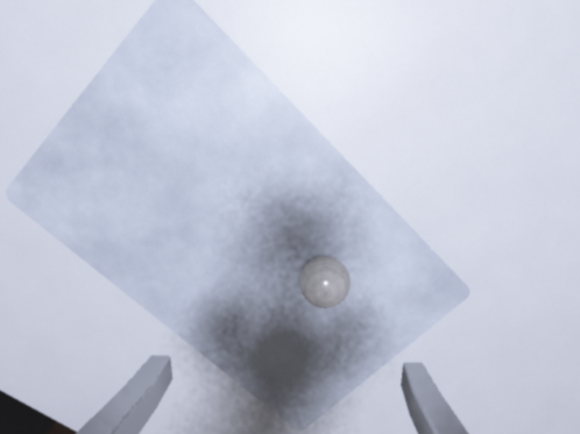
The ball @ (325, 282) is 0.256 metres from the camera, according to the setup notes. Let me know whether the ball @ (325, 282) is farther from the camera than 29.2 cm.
no

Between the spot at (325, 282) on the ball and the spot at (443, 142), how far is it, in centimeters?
around 12.1 cm

